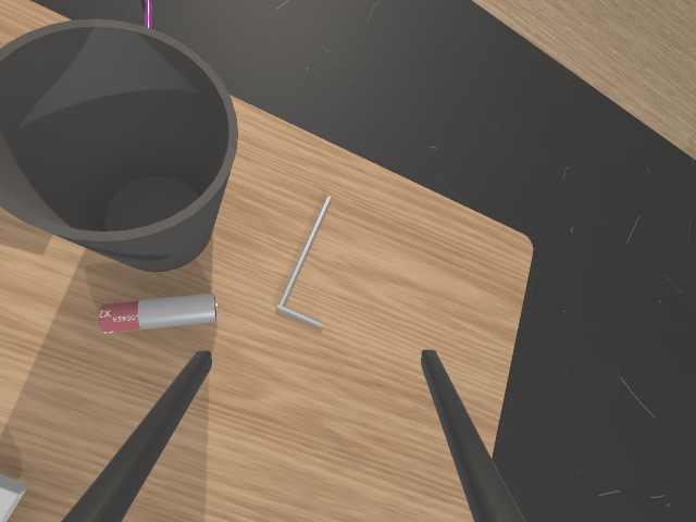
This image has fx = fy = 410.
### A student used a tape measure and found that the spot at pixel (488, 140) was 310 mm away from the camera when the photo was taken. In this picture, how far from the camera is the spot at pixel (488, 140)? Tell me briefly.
It's 310 mm, as stated.

